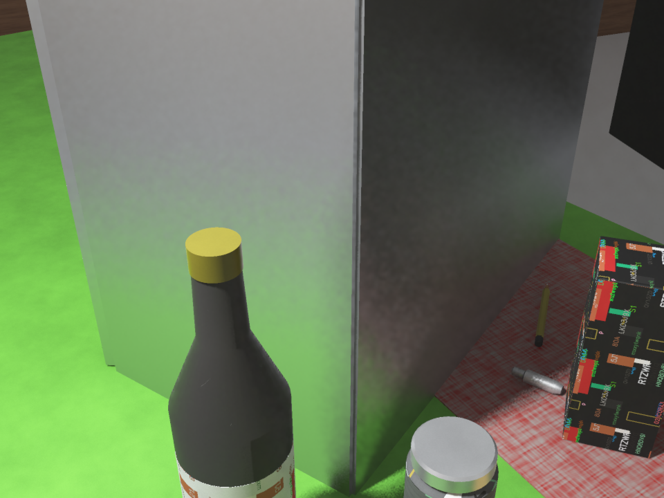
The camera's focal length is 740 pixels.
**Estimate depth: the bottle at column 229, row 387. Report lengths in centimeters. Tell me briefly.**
About 42.4 cm from the camera.

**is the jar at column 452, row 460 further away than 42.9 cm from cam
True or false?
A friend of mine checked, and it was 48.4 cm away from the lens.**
True

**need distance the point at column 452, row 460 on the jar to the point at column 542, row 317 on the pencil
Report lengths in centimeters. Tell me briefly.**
37.3 cm

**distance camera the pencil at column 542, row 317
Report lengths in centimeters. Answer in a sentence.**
It's 81.8 cm away.

